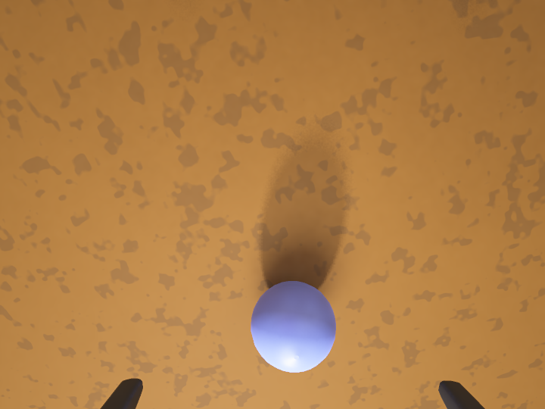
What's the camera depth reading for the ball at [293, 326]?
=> 0.14 m.
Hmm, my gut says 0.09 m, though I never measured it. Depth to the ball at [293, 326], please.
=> 0.14 m.
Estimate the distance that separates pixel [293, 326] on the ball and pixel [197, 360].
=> 0.09 m.
